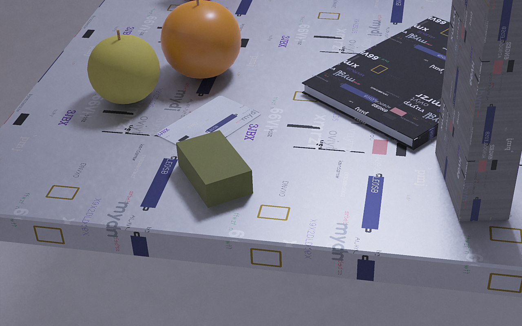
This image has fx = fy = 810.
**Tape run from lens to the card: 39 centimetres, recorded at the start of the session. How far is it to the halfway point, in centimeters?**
19.5 centimetres

